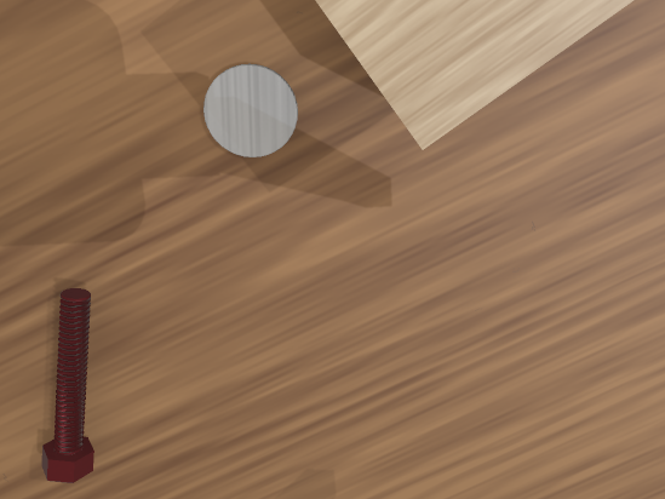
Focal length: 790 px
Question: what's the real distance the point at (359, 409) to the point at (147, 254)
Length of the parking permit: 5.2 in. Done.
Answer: 3 in

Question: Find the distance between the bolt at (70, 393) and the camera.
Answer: 8.8 in

